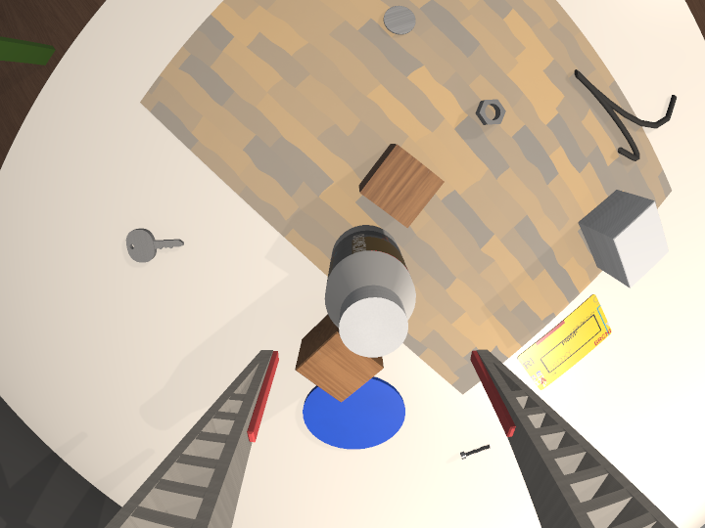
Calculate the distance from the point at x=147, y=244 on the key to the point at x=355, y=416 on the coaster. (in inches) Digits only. 8.4
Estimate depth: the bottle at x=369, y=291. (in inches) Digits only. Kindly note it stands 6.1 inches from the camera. 6.1
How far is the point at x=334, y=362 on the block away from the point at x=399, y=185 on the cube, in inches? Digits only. 4.6
